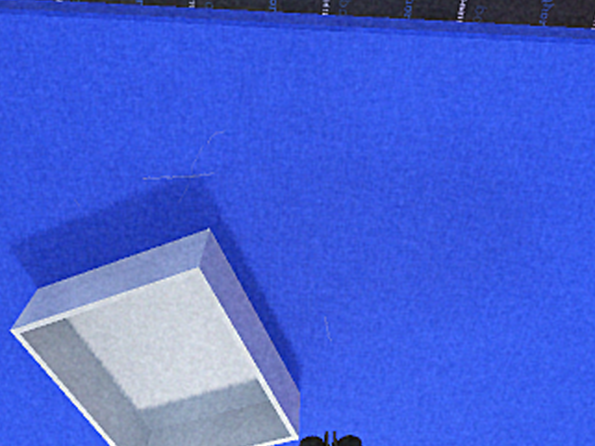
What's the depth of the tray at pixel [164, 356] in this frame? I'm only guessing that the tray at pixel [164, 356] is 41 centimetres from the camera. 37.7 centimetres
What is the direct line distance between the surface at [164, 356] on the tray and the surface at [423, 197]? 19.8 centimetres
